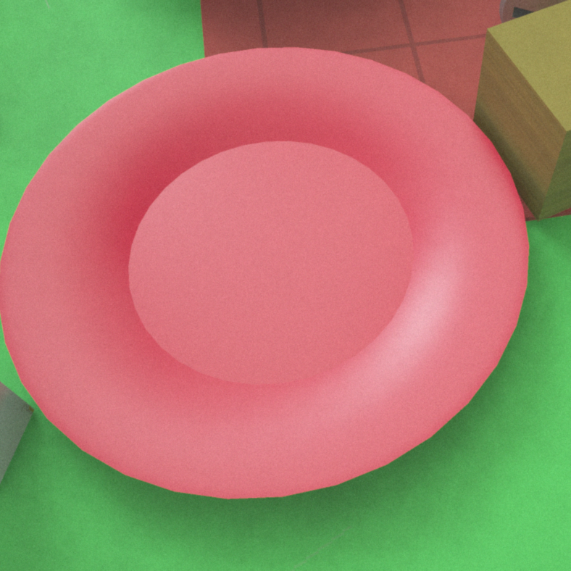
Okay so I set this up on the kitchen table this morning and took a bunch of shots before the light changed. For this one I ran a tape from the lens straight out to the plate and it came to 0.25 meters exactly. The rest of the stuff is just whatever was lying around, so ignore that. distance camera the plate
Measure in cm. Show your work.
Distance = 25.0 cm (your figure)
So the depth is 25.0 cm.
